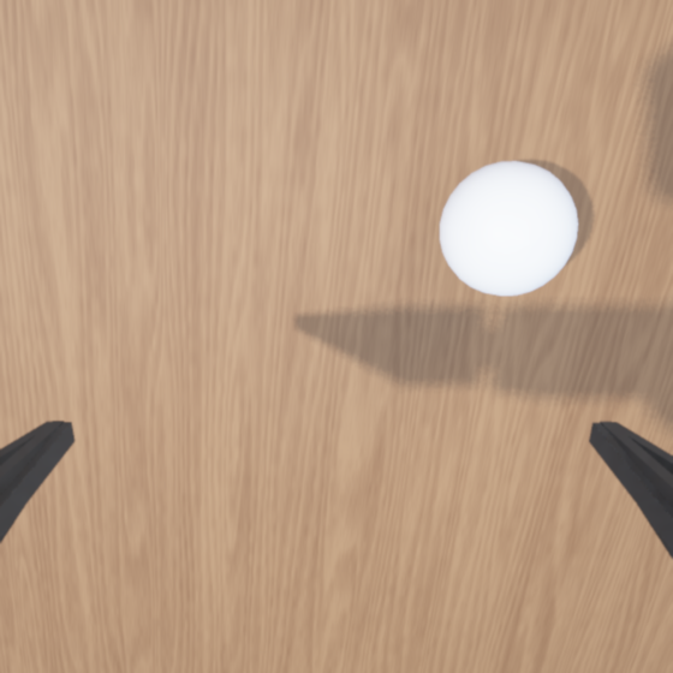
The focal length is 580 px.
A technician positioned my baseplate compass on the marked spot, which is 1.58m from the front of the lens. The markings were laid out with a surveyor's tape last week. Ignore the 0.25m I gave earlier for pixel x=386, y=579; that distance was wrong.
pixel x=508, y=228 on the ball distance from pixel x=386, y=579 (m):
0.164
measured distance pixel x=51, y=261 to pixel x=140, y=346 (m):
0.041
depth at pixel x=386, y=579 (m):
0.249
